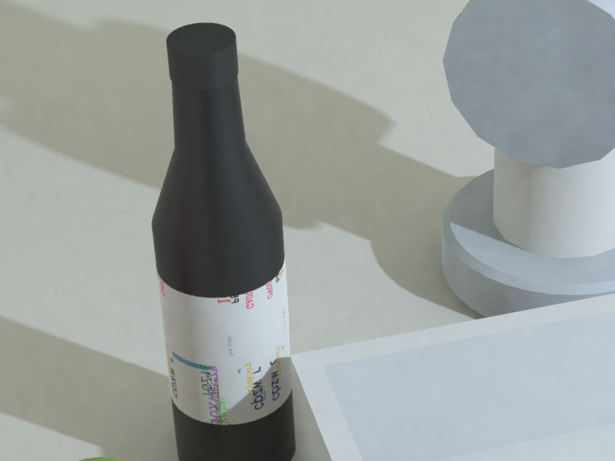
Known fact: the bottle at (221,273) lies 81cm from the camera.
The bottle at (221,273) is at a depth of 81cm.
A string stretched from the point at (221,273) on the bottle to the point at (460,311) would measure 23cm.
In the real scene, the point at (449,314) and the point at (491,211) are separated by 7cm, point to point.
